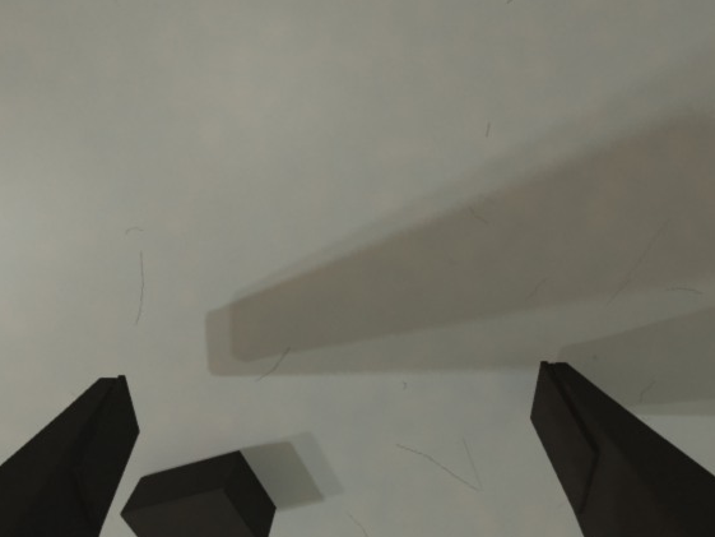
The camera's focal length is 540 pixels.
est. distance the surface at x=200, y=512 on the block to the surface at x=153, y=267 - 0.064 metres.
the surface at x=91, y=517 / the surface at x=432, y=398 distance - 0.077 metres.
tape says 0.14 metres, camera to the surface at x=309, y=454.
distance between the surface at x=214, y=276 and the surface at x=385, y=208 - 0.041 metres.
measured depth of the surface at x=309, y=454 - 0.14 metres.
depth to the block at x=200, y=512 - 0.134 metres.
